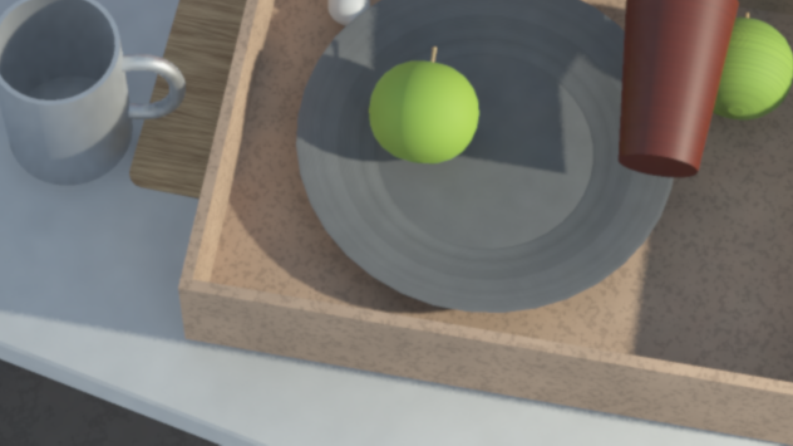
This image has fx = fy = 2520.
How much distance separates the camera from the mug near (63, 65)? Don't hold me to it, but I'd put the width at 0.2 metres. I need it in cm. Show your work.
Real size: about 11.8 cm
Edges: (3, 14), (127, 147)
Size in the image = sqrt((127 - 3)^2 + (147 - 14)^2) = 182 px
Depth = focal length * real size / size in the image = 2520 * 11.8 / 182 = 163.4 cm
